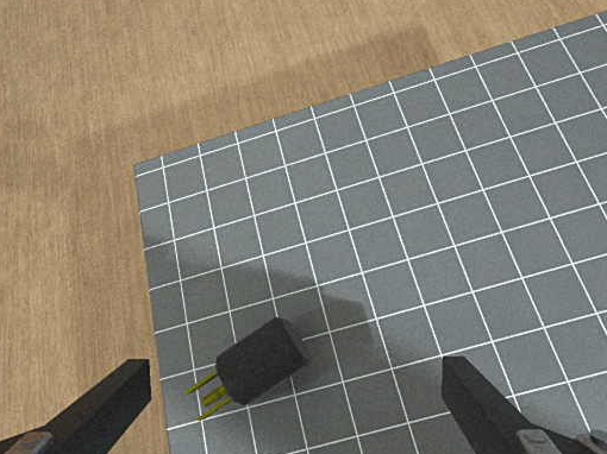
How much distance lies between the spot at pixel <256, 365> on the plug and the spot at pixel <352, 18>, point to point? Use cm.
137.9cm.
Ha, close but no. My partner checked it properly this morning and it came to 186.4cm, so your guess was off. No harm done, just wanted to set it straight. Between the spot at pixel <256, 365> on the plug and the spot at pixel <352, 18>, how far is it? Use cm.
186.4cm.
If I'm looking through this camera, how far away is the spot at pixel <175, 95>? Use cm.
182.6cm.
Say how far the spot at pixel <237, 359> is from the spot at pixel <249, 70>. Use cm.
175.6cm.
